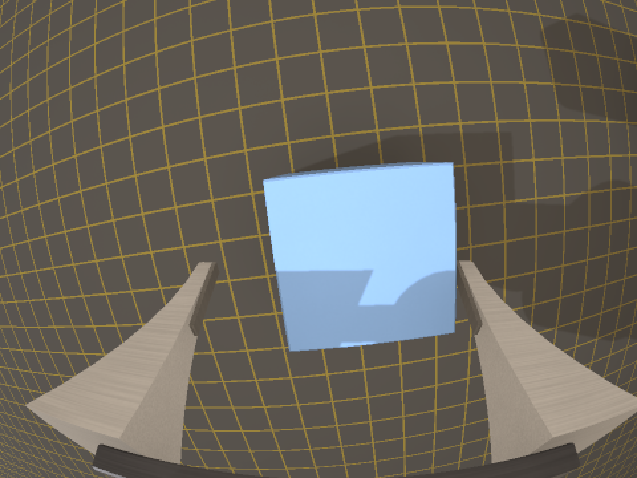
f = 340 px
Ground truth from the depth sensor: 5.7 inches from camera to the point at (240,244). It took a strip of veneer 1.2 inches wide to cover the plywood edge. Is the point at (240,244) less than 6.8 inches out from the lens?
Yes
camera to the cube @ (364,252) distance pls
3.6 inches
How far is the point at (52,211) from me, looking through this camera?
5.7 inches
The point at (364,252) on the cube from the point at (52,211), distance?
6.6 inches
